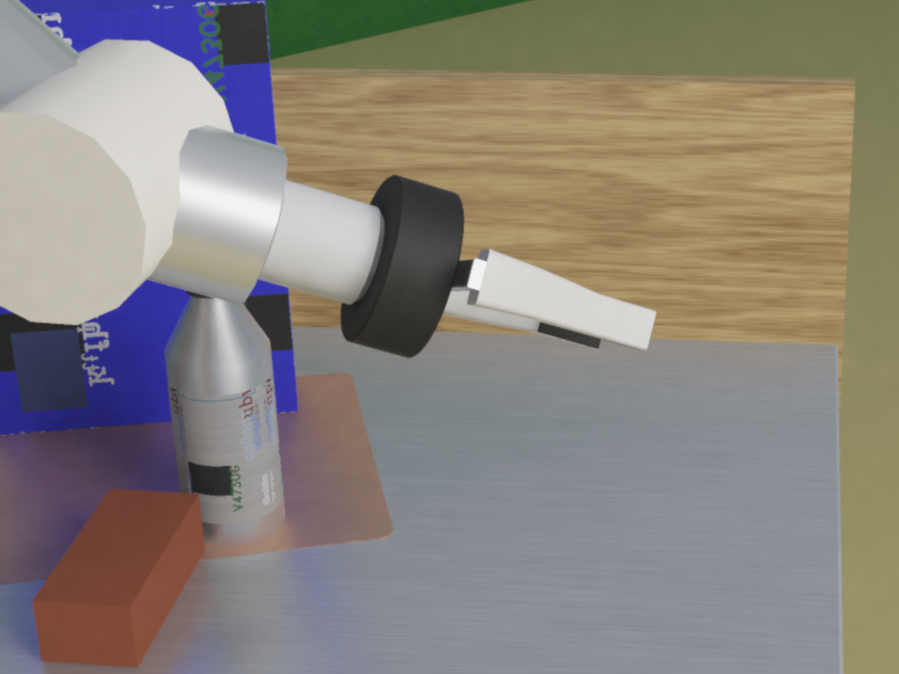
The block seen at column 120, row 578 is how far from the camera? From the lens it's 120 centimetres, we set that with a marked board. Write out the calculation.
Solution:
Depth: about 120.0 cm, as given
There's nothing to calculate: the depth is 120.0 cm.
